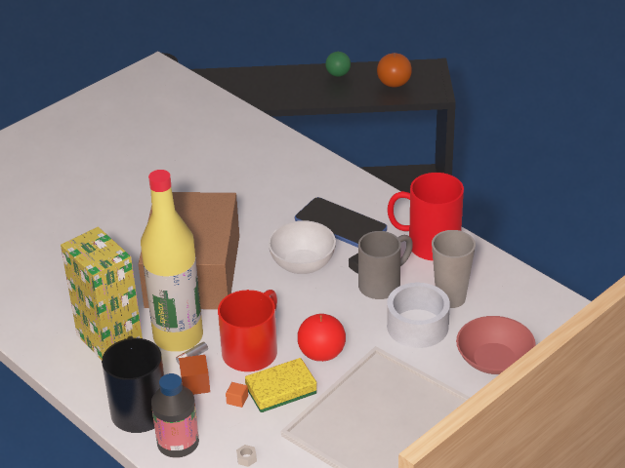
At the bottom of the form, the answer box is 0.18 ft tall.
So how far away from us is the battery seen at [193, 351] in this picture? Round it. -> 7 ft
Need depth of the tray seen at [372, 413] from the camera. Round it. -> 7 ft
